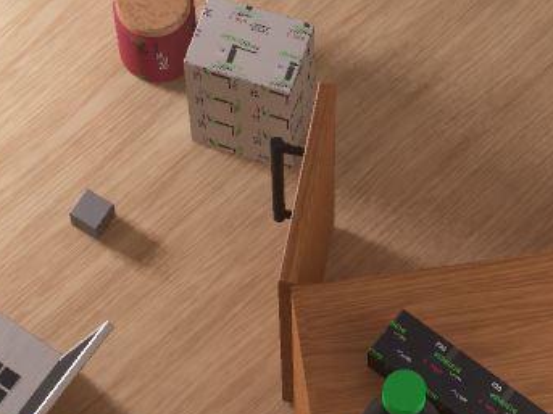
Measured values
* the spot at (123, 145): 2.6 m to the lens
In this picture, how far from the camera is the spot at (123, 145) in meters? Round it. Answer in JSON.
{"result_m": 2.6}
